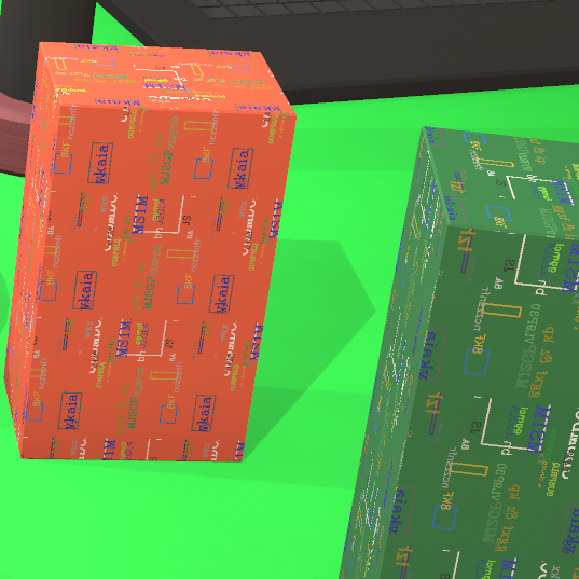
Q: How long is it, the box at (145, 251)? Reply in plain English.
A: It comes to about 164 millimetres.
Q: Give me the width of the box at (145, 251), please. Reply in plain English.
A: The box at (145, 251): about 101 millimetres.
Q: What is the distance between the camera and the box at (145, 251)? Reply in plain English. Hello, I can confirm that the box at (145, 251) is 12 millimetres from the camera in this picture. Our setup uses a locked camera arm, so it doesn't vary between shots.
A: That 12 millimetres doesn't fit this picture. I'd estimate 838 millimetres.
